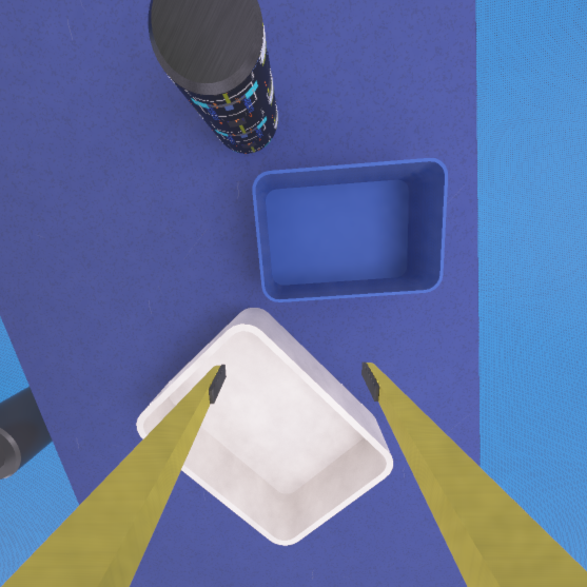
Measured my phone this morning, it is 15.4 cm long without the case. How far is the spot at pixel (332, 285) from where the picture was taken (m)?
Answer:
Approximately 0.277 meters
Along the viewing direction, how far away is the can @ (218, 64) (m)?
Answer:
Approximately 0.148 meters
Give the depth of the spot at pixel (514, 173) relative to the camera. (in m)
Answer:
Approximately 1.111 meters
